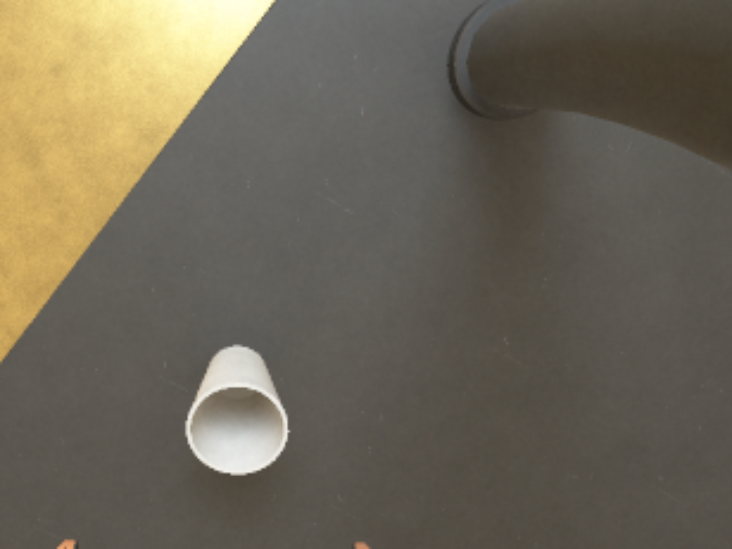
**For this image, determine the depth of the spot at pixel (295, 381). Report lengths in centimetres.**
57.8 centimetres from the camera.

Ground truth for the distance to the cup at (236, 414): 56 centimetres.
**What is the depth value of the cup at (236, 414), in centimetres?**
56 centimetres, going by the figure you gave.

